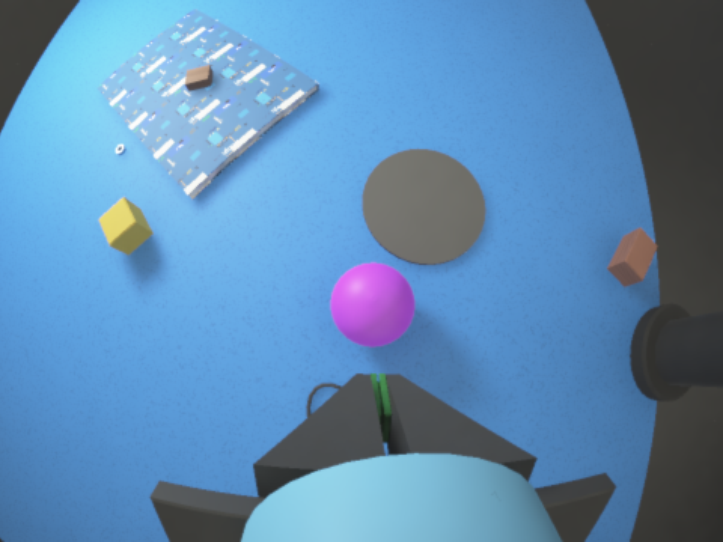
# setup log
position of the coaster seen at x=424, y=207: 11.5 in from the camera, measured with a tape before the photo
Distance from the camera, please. You said it's 11.5 in.
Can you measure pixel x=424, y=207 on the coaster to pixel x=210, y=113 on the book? Straight line: 8.5 in.
